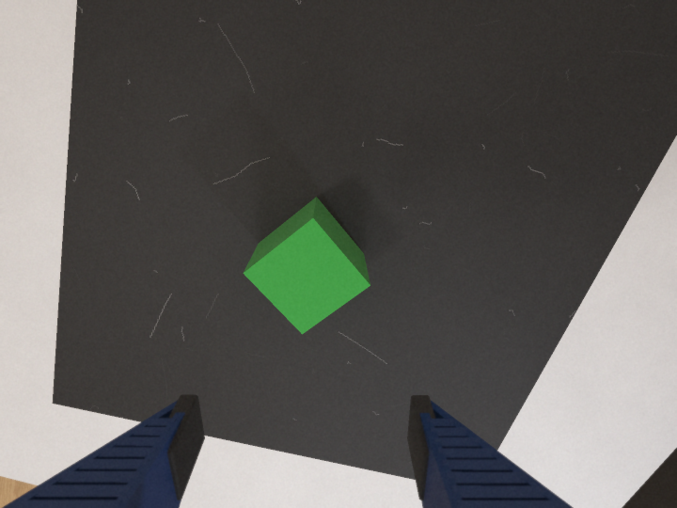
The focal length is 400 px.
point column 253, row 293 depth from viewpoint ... 28.8 cm.
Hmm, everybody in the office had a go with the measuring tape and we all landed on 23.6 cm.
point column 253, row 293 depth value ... 23.6 cm.
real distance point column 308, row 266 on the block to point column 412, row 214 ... 7 cm.
